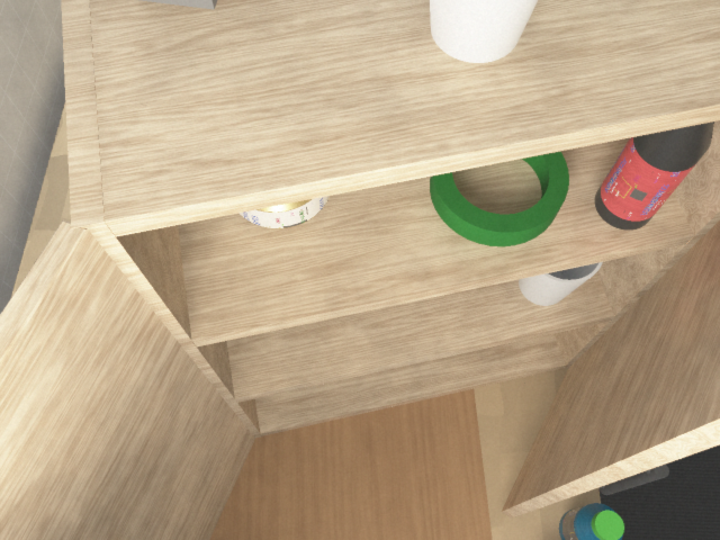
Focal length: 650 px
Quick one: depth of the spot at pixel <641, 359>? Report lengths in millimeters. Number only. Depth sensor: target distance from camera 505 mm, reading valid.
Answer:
505
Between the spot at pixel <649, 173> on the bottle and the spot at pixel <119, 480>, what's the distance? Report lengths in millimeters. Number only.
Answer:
426
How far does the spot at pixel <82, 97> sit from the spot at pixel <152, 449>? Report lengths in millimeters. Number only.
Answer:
273
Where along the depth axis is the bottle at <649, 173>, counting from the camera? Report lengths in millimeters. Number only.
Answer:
453
